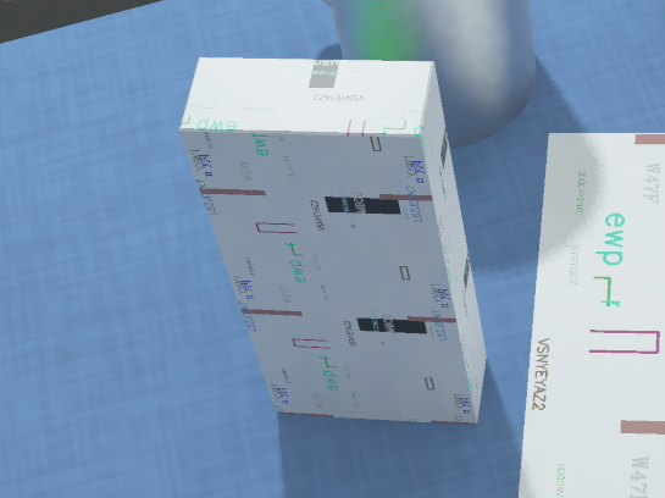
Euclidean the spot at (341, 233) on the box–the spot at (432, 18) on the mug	153 mm
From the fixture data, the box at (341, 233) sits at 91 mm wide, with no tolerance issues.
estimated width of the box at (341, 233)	91 mm
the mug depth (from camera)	833 mm
